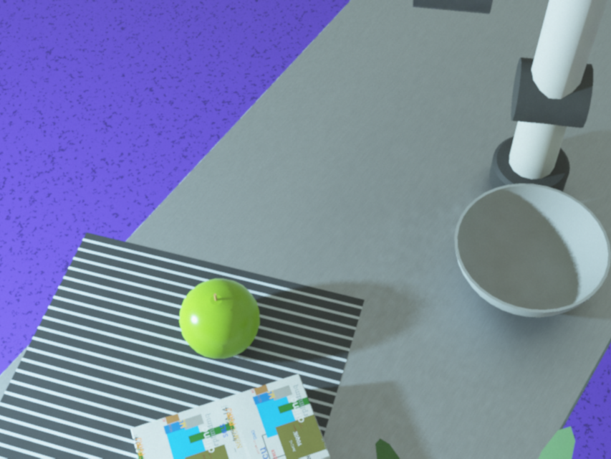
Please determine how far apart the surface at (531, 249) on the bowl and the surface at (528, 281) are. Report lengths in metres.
0.041 m
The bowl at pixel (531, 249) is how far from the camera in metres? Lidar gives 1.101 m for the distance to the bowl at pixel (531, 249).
1.101 m
